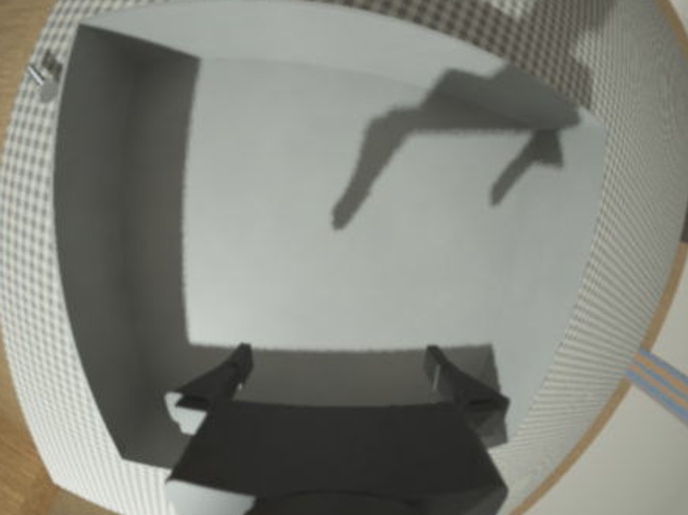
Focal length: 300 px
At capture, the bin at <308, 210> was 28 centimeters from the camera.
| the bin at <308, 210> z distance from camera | 28 centimeters |
